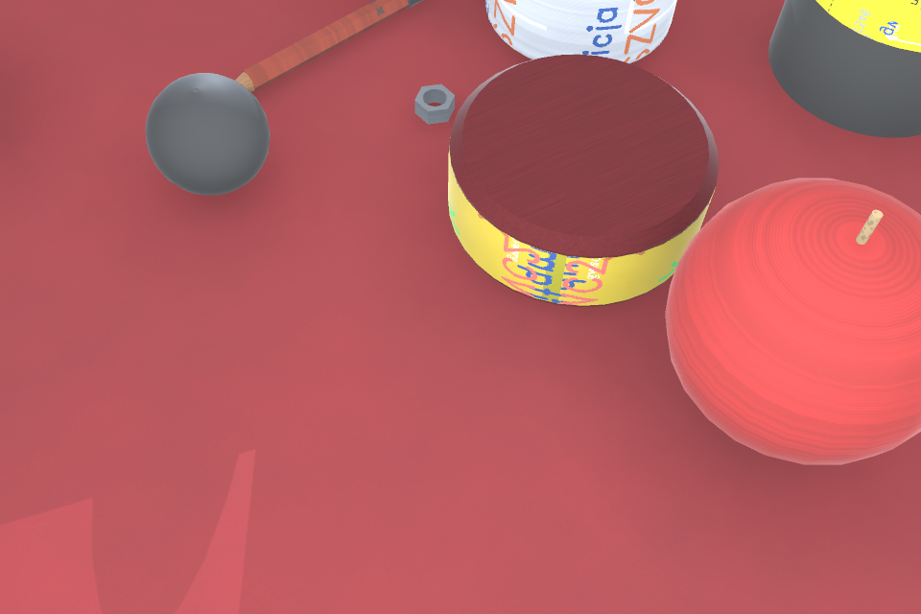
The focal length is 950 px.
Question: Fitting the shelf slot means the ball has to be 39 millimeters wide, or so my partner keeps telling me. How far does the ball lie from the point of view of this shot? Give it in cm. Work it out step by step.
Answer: True size ~ 3.9 cm
Edges: (146, 133), (270, 133)
Size in pixels = 270 - 146 = 124 px
Distance = focal length * true size / size in pixels = 950 * 3.9 / 124 = 29.9 cm
